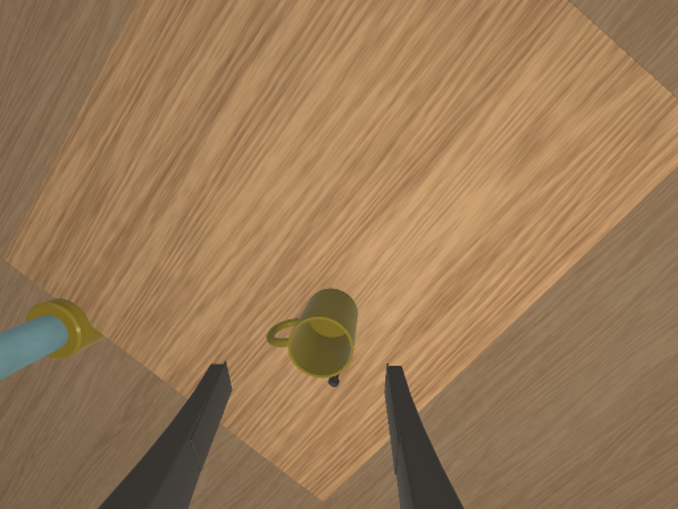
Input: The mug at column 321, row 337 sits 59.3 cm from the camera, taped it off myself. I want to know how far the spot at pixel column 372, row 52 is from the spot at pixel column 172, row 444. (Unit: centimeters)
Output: 55.2 cm.
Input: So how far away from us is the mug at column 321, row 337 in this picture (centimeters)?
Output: 59.3 cm.
